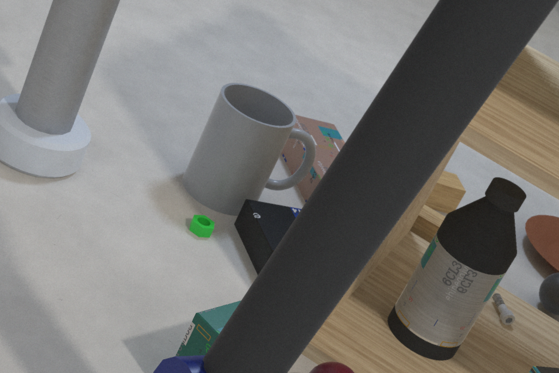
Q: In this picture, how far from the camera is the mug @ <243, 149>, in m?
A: 1.006
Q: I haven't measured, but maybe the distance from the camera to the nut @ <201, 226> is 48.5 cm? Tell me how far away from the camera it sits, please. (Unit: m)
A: 0.983
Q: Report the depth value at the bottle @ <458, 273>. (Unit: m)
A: 0.912
